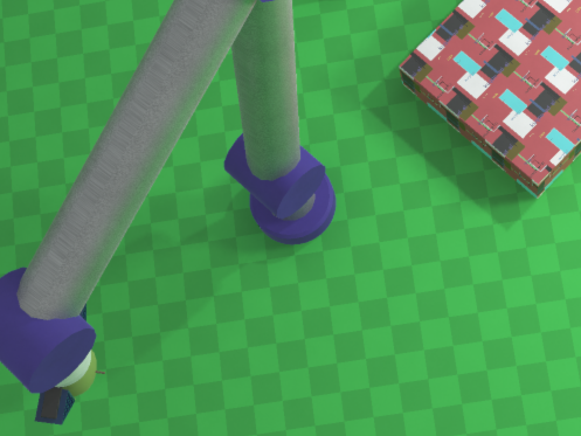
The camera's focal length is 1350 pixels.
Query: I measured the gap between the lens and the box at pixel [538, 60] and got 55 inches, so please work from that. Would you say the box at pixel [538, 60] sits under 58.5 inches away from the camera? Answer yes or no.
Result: Yes.
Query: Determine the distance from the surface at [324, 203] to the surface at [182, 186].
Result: About 6.5 inches.
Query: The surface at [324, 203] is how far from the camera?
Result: About 55.6 inches.
